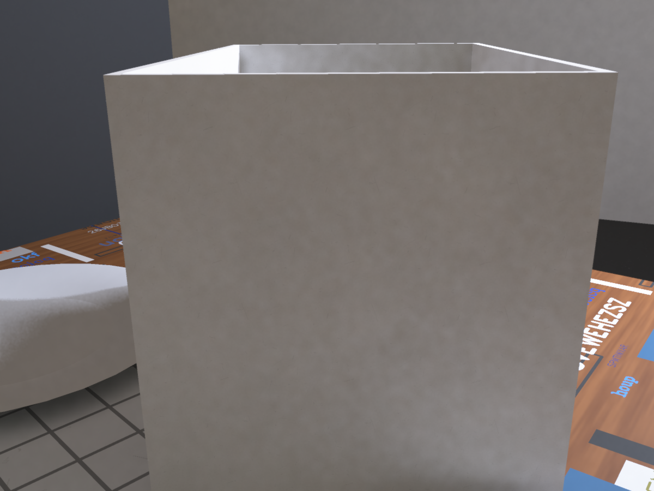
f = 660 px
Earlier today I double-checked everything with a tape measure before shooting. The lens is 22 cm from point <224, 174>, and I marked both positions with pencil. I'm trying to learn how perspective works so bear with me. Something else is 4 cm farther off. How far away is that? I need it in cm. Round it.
26 cm.
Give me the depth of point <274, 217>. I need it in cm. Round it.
22 cm.
